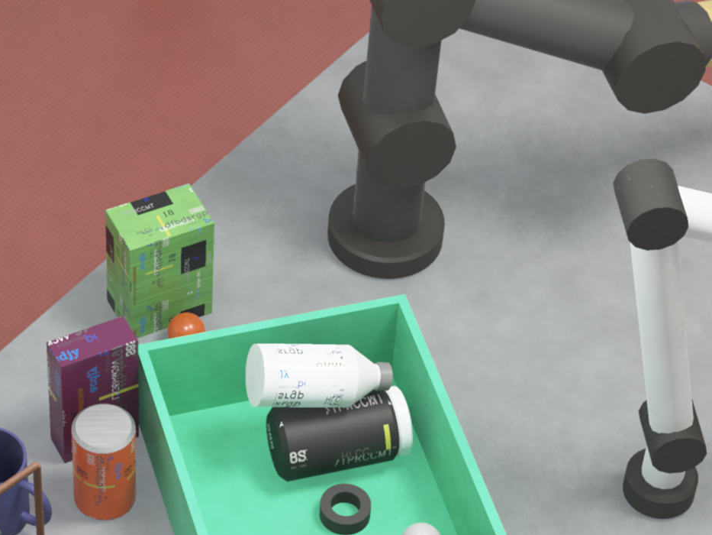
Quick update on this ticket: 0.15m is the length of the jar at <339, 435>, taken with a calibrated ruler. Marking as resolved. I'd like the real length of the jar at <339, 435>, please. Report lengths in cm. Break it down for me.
Physical size: about 15.0 cm (given)
Answer: 15.0 cm
